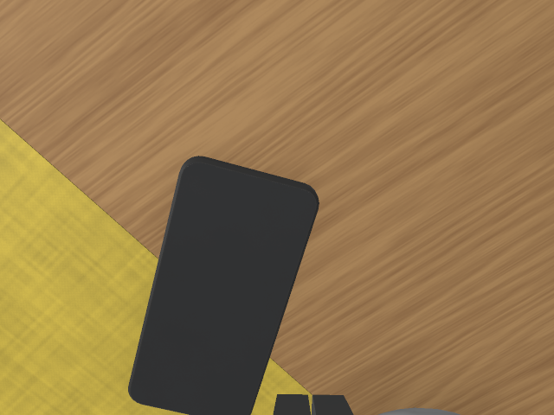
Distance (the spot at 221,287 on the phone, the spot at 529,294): 0.172 metres
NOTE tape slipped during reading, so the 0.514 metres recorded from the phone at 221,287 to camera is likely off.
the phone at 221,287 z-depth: 0.283 metres
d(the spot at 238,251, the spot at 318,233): 0.044 metres
